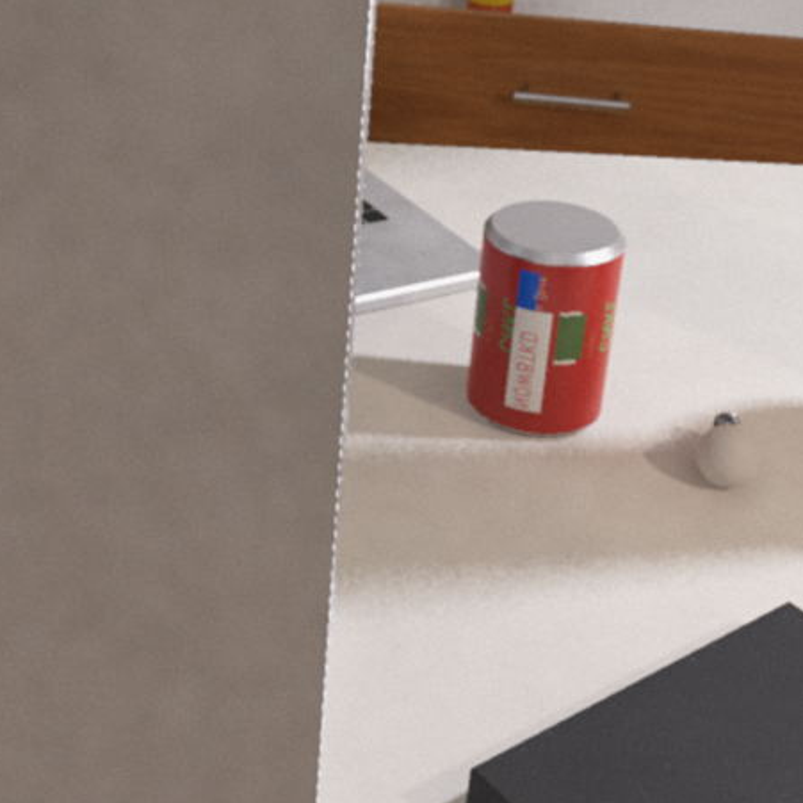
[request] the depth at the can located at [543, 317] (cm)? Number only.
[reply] 79.8
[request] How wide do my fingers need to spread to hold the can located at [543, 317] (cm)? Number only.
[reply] 7.1
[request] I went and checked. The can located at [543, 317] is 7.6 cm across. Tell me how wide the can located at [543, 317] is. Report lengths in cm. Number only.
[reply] 7.6
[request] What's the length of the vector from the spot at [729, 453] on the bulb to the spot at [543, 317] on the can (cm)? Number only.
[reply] 12
